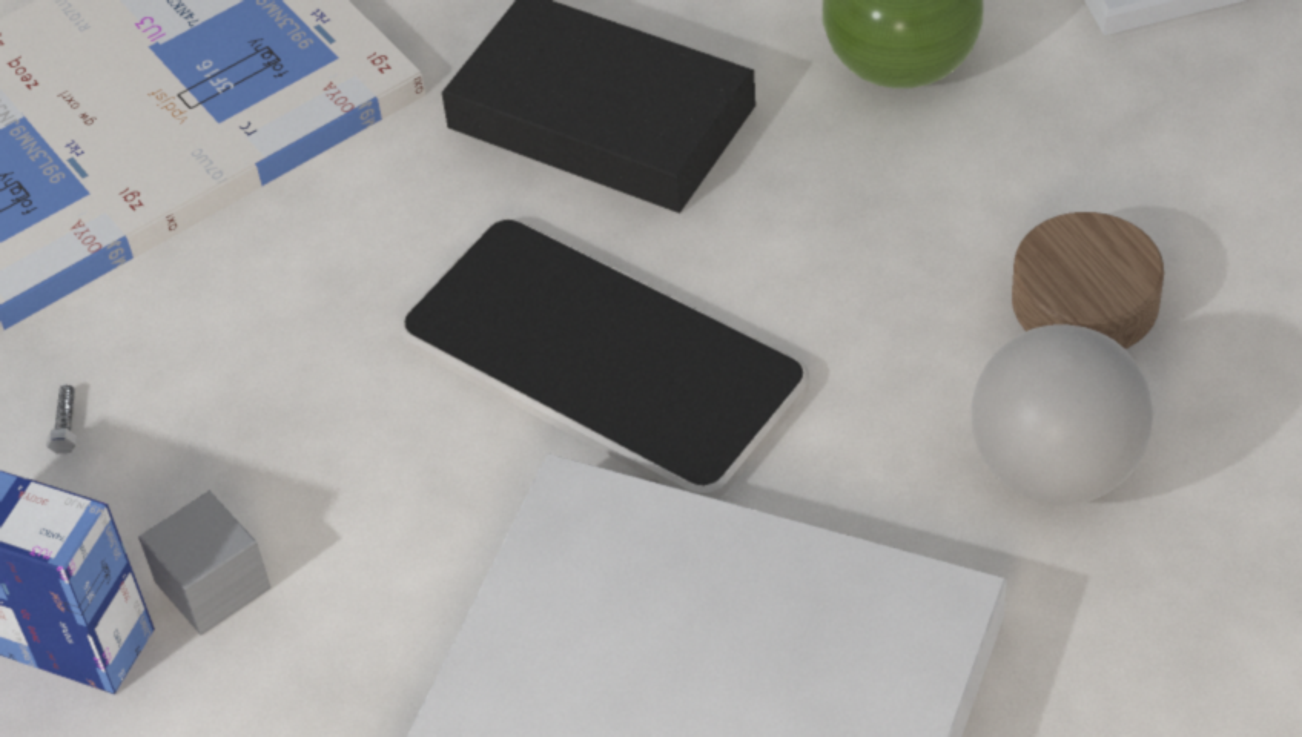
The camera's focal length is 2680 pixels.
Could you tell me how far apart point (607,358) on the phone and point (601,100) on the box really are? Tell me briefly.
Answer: About 117 millimetres, straight-line.
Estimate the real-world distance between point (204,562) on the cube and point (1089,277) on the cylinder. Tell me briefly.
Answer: About 329 millimetres.
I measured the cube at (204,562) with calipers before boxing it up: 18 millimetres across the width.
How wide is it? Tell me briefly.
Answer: 18 millimetres, as you mentioned.
